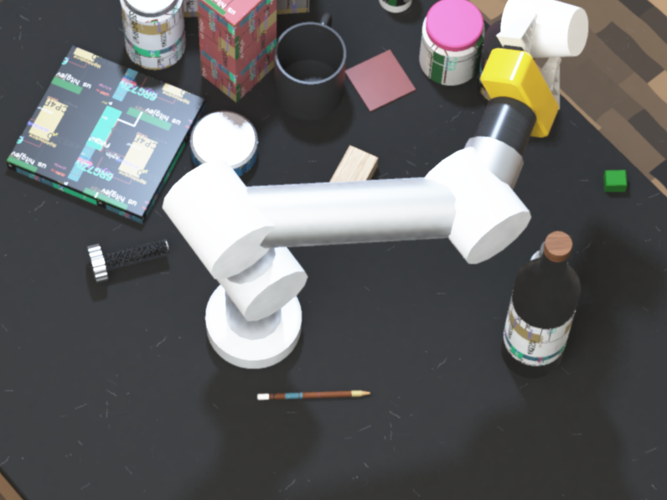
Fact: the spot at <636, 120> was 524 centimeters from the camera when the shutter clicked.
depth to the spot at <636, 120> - 524 centimeters
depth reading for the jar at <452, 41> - 415 centimeters
